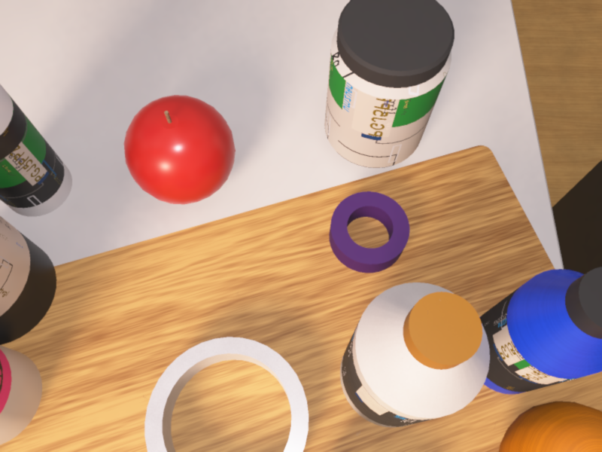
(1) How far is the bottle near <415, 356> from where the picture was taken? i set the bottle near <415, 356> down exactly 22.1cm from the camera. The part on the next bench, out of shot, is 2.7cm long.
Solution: 22.1cm
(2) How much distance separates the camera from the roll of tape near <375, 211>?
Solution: 37.8cm
